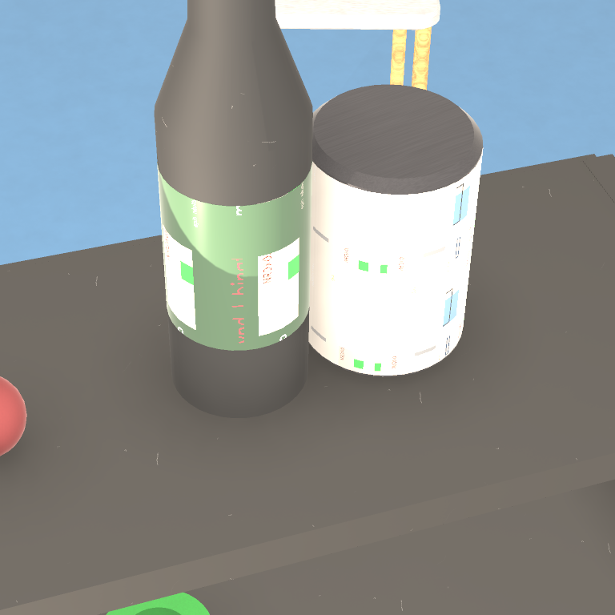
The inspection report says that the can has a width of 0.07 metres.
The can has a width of 0.07 metres.
